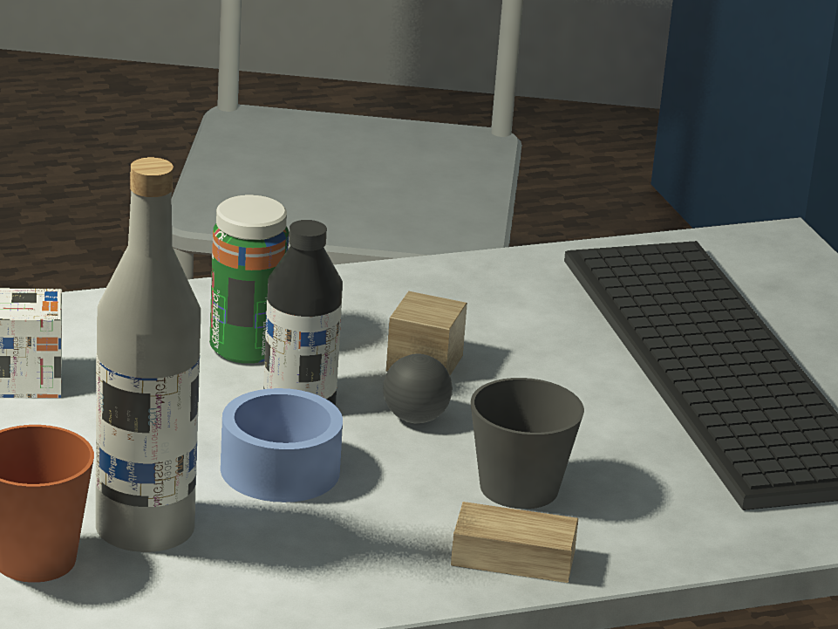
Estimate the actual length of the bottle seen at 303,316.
Approximately 0.14m.

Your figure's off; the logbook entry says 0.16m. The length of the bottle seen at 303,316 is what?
0.16m.

